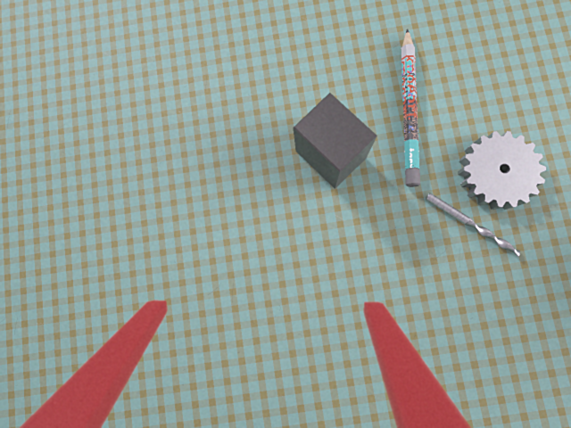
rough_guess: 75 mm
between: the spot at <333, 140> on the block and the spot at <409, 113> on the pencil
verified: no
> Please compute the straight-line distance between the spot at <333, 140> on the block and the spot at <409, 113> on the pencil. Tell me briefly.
About 78 mm apart.
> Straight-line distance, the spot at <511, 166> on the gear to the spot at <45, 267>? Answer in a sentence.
The distance is about 345 mm.
